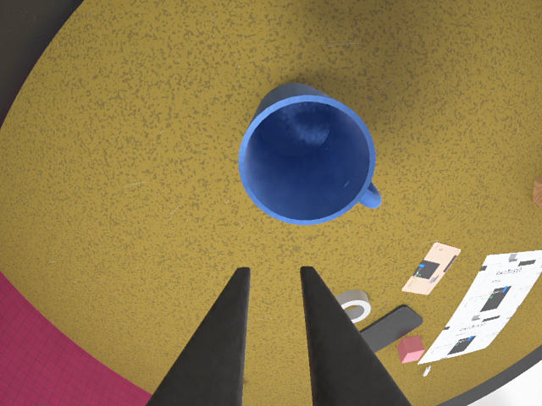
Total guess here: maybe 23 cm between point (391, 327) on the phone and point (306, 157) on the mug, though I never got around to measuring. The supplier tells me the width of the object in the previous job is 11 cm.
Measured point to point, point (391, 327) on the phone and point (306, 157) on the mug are 31 cm apart.
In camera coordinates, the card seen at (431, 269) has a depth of 32 cm.
